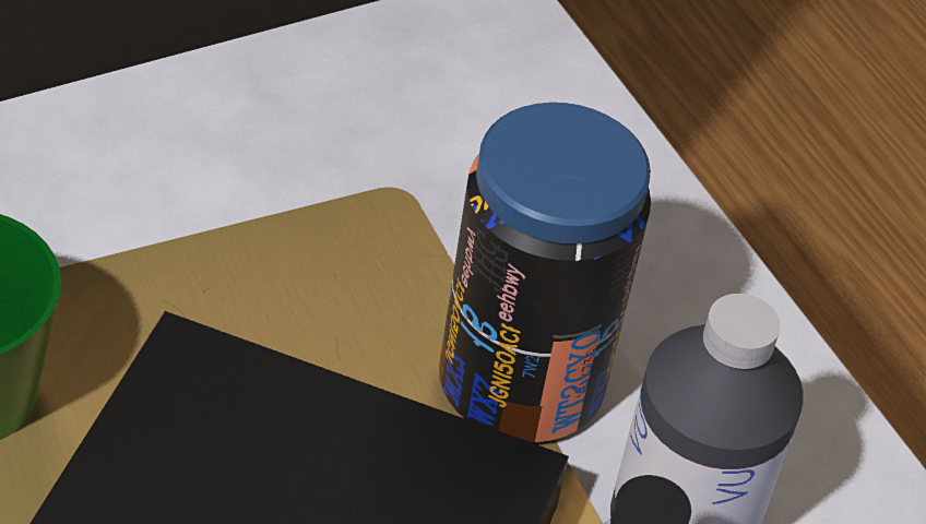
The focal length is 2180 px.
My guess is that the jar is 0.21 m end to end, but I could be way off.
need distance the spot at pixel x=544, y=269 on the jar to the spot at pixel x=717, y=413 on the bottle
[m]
Approx. 0.095 m

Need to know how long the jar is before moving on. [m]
Approx. 0.16 m

